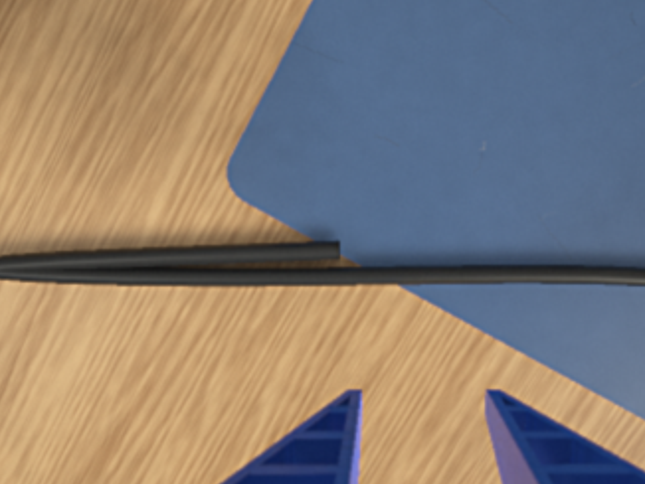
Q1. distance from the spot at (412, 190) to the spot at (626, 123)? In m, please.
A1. About 0.078 m.

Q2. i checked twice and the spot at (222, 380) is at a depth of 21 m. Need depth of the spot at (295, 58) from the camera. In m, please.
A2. About 0.214 m.

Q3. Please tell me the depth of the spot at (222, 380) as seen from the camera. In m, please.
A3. I think there's been a mix-up: it looks like 0.24 m, not 21 m.

